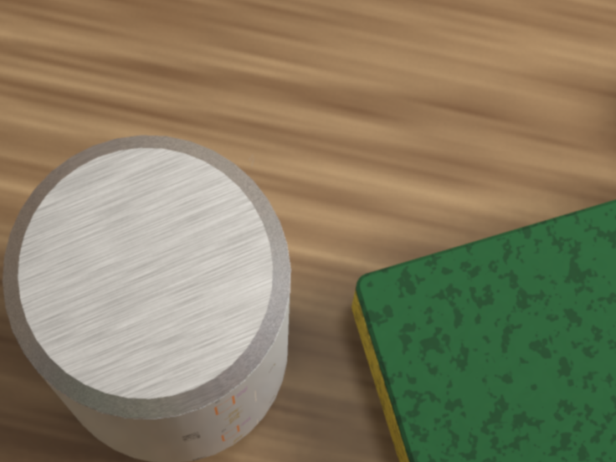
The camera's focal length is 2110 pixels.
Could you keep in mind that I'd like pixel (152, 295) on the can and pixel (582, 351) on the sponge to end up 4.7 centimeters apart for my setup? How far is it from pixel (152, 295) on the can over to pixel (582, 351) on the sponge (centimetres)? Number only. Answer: 13.9
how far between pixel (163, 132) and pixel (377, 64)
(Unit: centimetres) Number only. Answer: 6.5
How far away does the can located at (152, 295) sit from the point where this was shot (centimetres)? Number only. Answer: 47.7
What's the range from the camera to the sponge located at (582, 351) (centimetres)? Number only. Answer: 56.2
